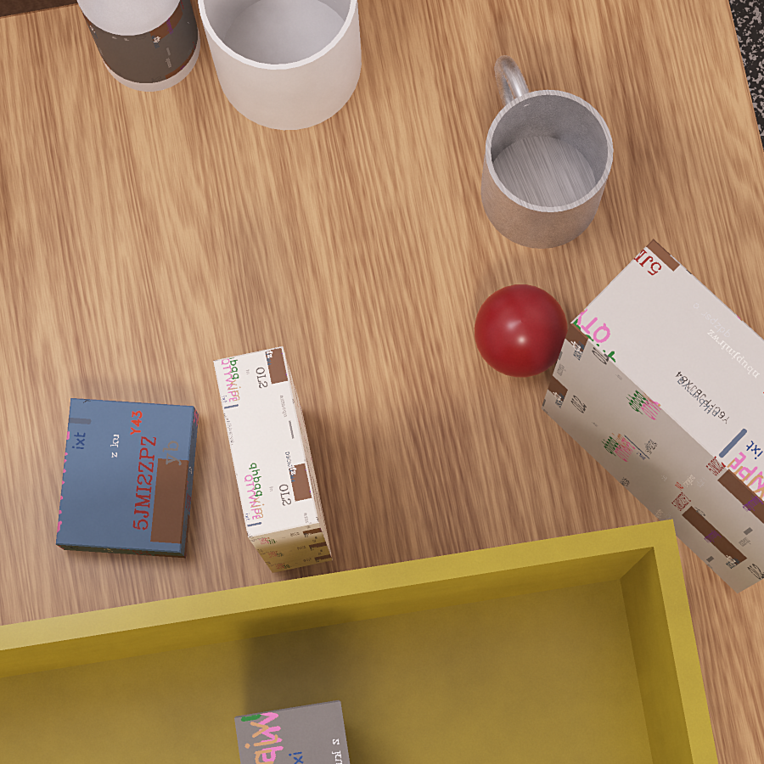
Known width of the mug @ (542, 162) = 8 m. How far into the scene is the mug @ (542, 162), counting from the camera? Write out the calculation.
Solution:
8 m can't be right, so I'll go by the picture.
Real size ~ 7.7 cm
Endpoints: (486, 147), (611, 162)
Size in the image = sqrt((611 - 486)**2 + (162 - 147)**2) = 126 px
Focal length ~ 1990 px
Distance from the camera = focal length * real size / size in the image = 1990 * 7.7 / 126 = 121.6 cm
